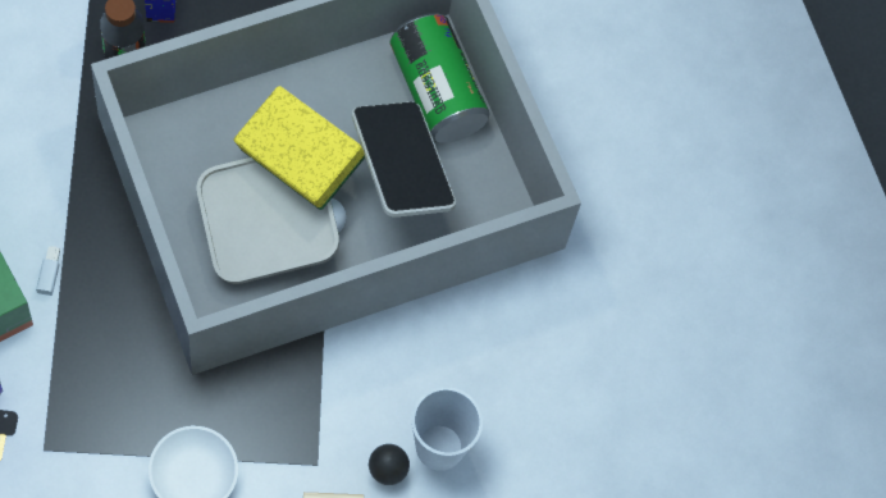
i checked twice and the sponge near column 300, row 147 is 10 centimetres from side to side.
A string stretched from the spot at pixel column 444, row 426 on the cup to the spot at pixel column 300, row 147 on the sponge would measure 42 centimetres.
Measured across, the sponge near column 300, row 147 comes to 10 centimetres.
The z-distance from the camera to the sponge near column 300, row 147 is 290 centimetres.
